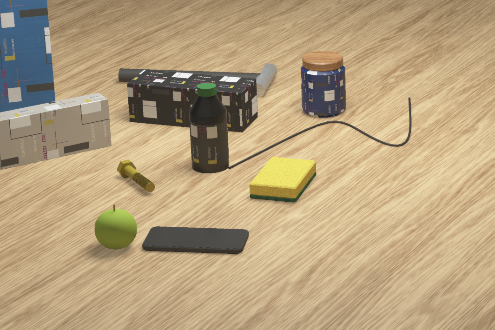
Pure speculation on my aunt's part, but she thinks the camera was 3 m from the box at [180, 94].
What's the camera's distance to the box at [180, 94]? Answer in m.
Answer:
2.82 m
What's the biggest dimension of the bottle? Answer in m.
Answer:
0.14 m
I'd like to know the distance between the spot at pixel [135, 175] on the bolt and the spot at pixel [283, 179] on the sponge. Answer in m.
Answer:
0.24 m
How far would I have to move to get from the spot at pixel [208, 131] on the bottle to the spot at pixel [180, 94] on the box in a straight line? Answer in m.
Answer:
0.22 m
